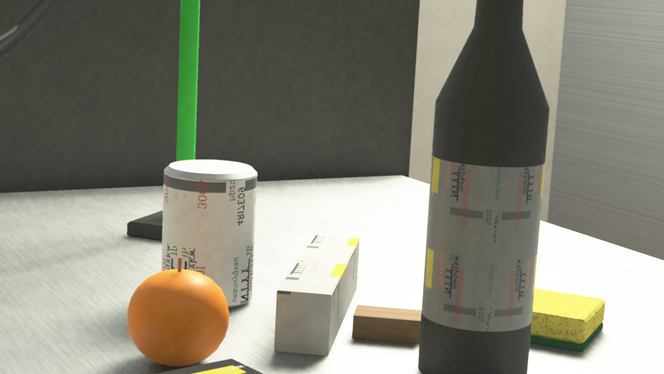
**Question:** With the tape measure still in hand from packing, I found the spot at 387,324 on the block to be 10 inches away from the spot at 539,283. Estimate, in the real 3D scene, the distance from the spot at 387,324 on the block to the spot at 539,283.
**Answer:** Measured point to point, the spot at 387,324 on the block and the spot at 539,283 are 10 inches apart.

